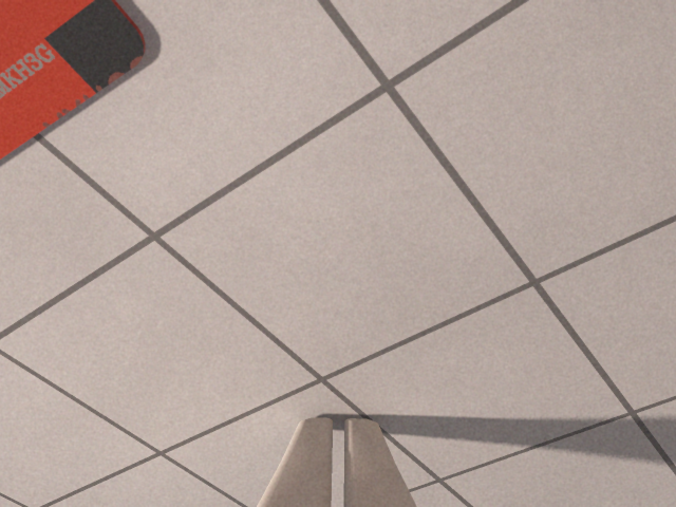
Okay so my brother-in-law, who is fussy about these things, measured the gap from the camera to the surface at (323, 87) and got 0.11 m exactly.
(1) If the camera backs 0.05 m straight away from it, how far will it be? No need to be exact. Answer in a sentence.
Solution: It works out to 0.16 m.
